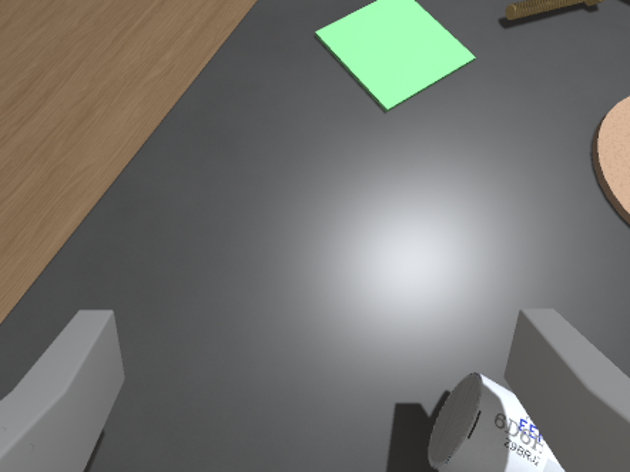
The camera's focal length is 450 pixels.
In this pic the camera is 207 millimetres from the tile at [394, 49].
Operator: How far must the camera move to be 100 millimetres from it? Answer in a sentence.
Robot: That would be 107 millimetres.
